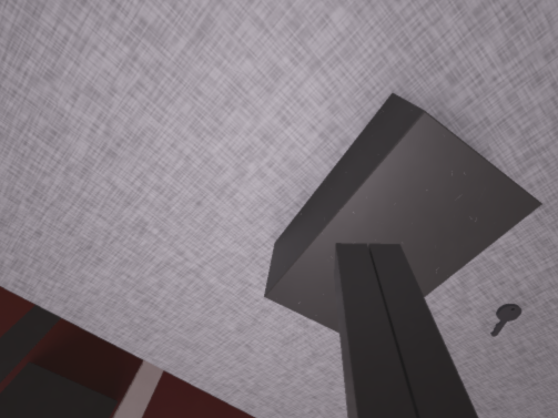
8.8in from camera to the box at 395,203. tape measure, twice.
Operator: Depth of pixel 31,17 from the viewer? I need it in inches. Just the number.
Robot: 10.7
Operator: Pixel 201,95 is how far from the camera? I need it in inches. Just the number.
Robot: 11.3
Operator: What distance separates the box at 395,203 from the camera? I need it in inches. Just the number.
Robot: 8.8
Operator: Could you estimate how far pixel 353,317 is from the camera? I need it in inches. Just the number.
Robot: 3.4
